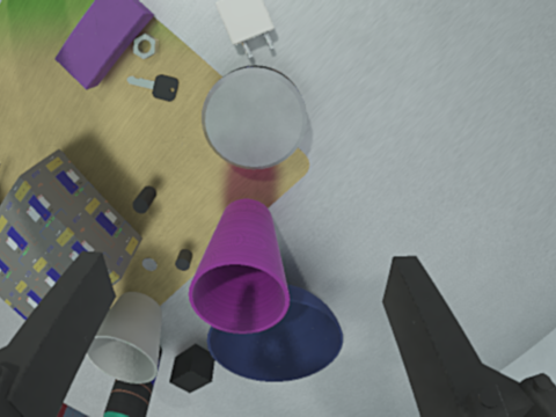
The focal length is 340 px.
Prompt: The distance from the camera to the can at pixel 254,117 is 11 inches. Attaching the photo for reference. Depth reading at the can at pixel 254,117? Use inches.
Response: 11 inches

